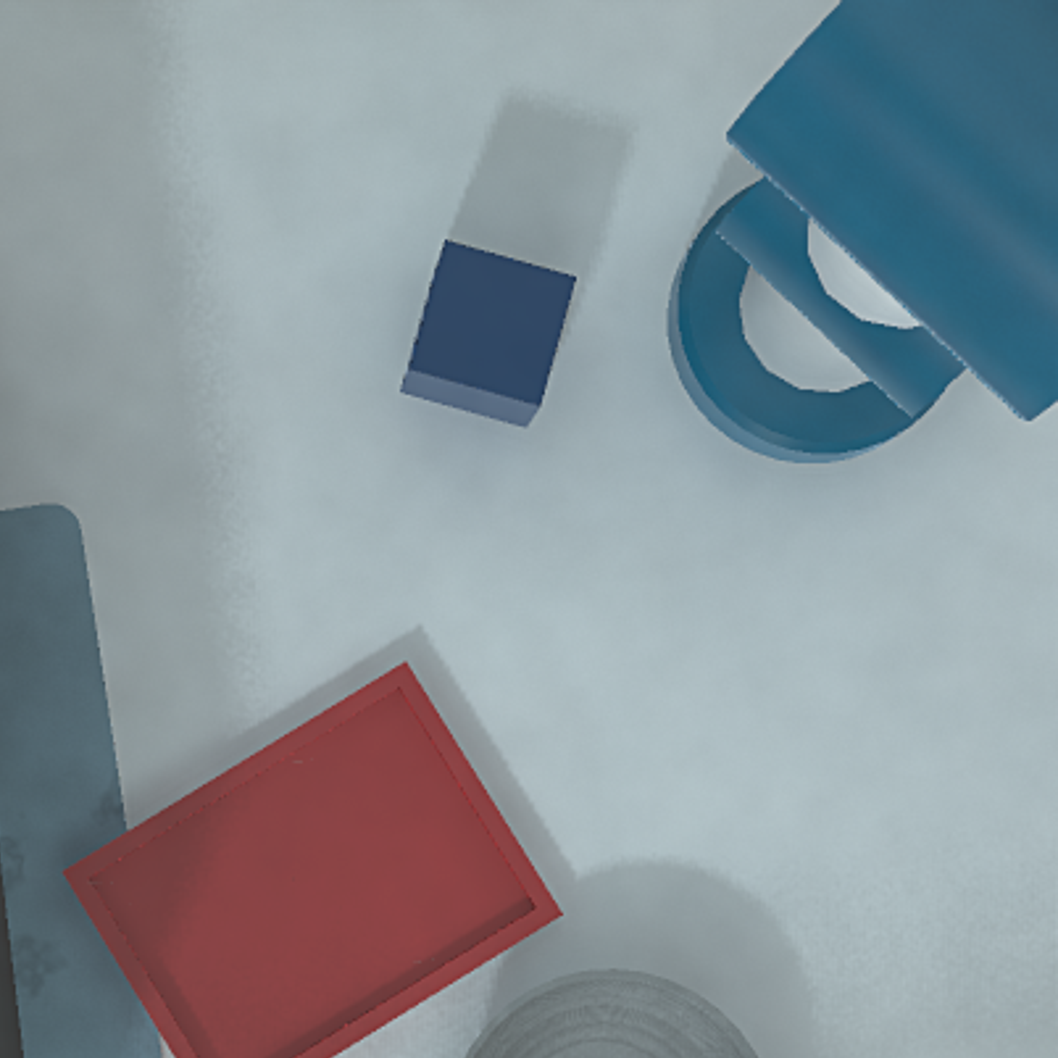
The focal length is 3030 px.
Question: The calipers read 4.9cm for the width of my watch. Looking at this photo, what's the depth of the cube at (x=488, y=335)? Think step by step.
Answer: True size ≈ 5.4 cm
Edges: (421, 315), (553, 352)
Apparent size = √((553 − 421)² + (352 − 315)²) = 137 px
Distance = focal length × true size ÷ apparent size = 3030 × 5.4 ÷ 137 = 119.4 cm
